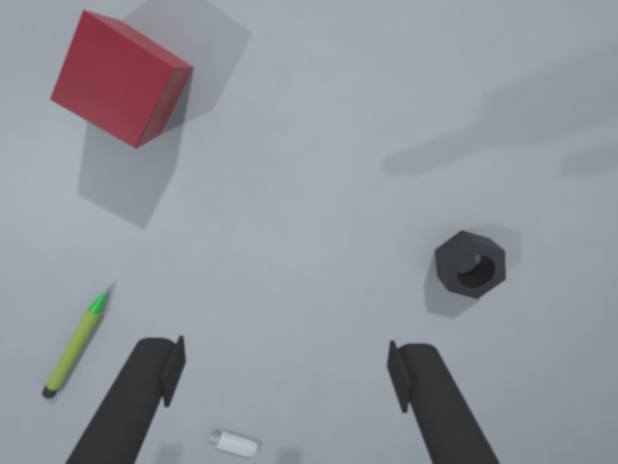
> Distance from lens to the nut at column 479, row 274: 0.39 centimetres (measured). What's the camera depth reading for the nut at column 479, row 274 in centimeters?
Roughly 23.4 centimetres. The 0.39 centimetres figure must have the wrong number or unit.
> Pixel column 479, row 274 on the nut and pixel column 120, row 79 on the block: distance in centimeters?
Approximately 21.1 centimetres.
